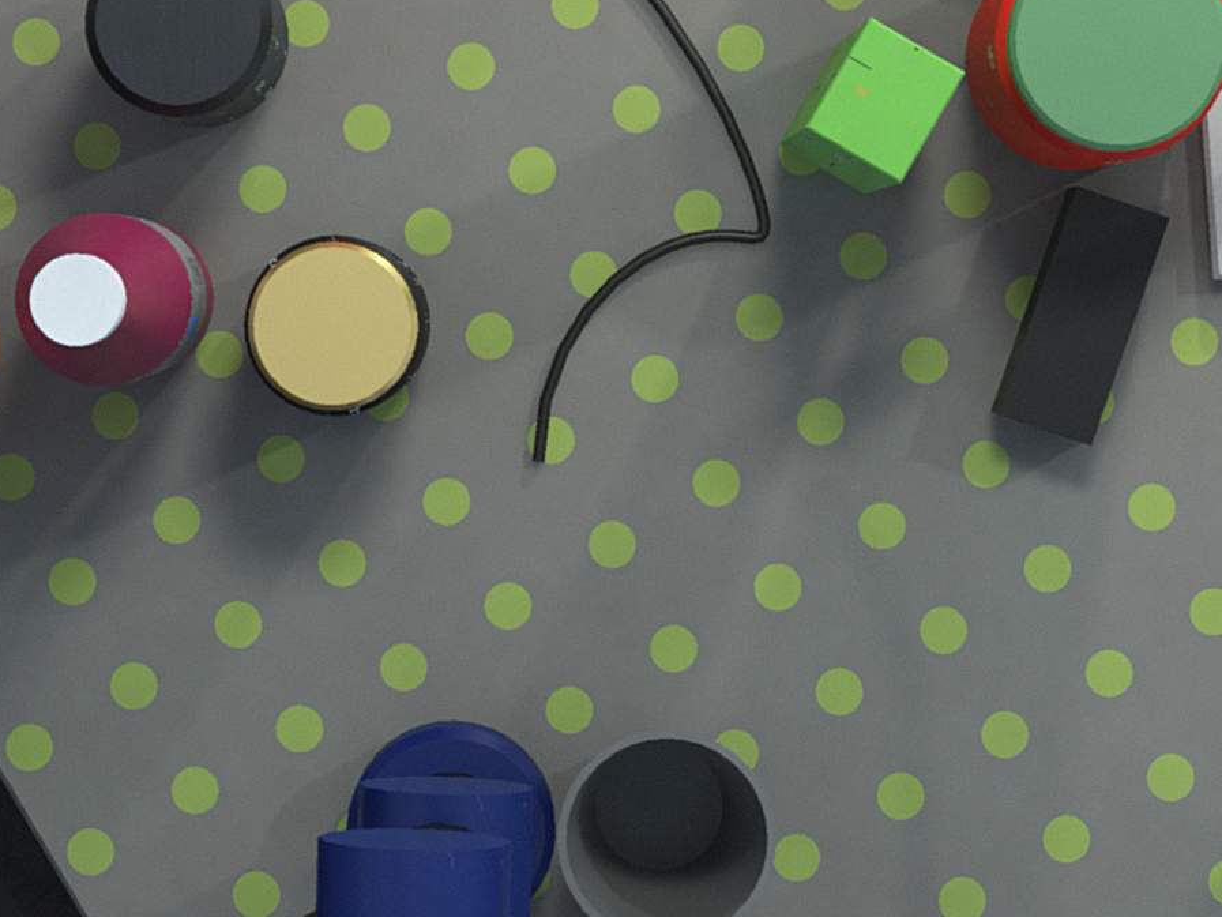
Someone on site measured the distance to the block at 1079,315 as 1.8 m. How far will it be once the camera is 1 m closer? That would be 0.8 m.
